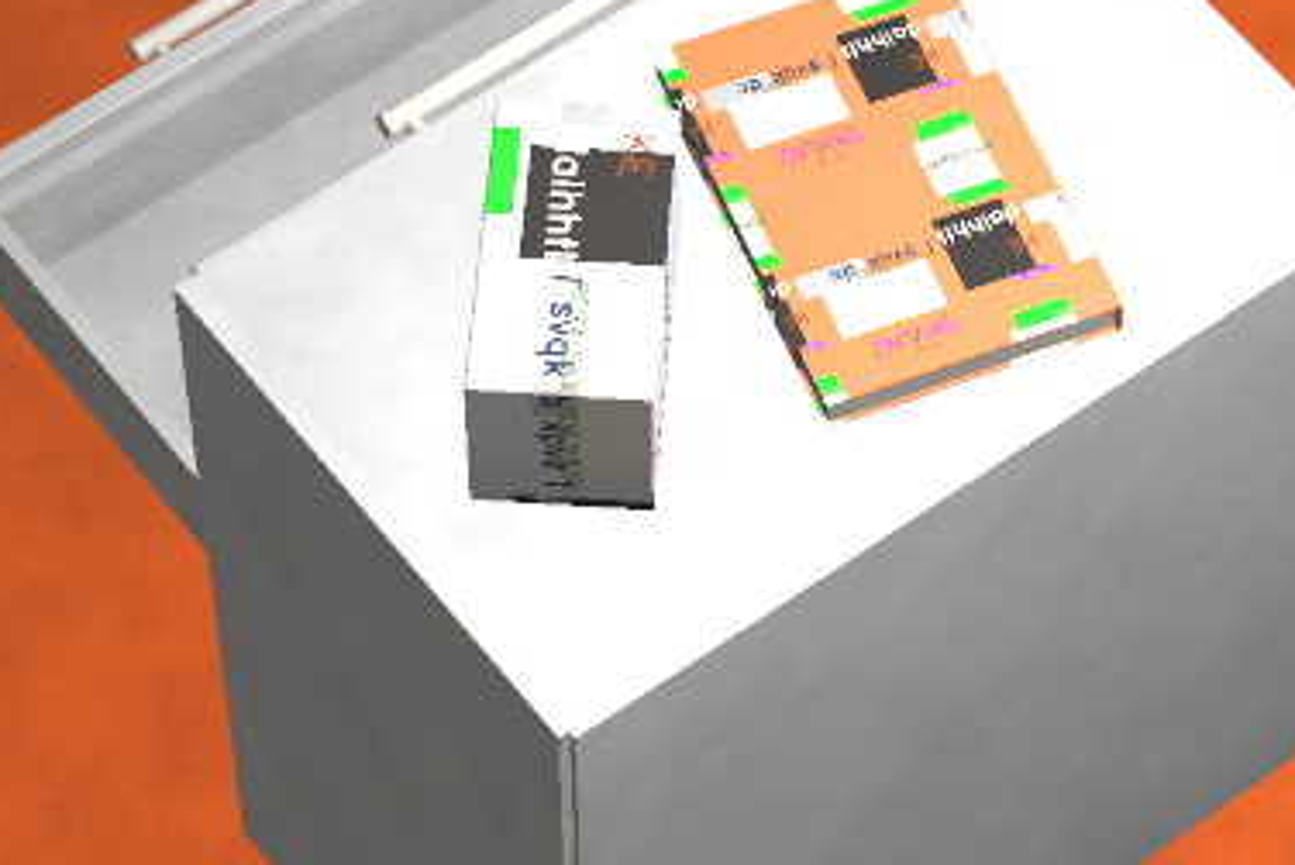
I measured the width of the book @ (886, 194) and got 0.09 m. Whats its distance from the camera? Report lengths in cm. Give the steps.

Actual size ≈ 9.0 cm, as given
Edge pixels: (746, 259), (1024, 122)
Apparent size = sqrt((1024 - 746)^2 + (259 - 122)^2) = 310 px
Focal length ≈ 5900 px
Depth = focal length * actual size / apparent size = 5900 * 9.0 / 310 = 171.3 cm
